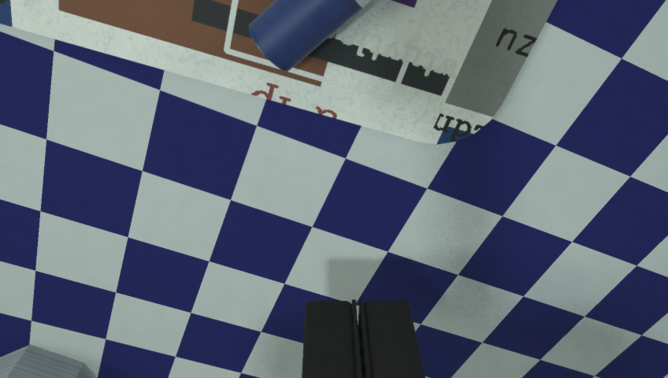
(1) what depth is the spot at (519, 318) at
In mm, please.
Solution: Approximately 176 millimetres.
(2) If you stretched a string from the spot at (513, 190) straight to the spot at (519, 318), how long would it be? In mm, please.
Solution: Approximately 61 millimetres.
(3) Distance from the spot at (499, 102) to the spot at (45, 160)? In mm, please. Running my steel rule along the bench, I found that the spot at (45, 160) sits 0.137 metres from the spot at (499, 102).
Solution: 137 millimetres.
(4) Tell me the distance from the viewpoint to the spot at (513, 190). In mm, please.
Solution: Approximately 145 millimetres.
